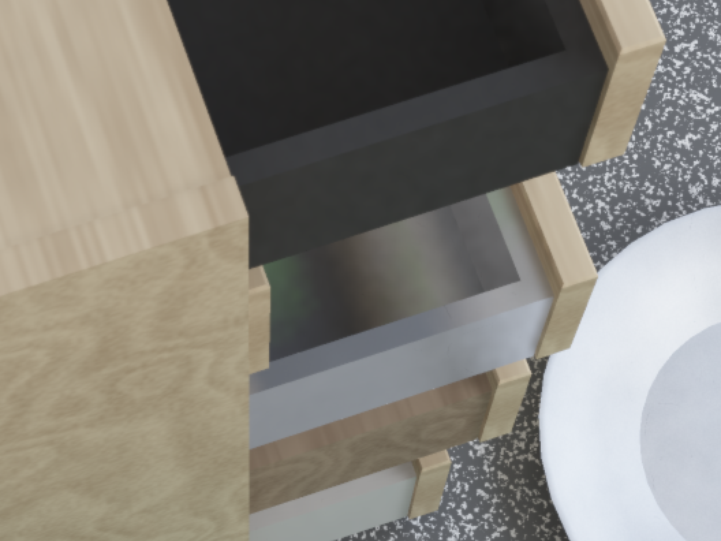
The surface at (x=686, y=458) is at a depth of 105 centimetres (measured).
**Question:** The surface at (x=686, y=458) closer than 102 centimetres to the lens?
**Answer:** no

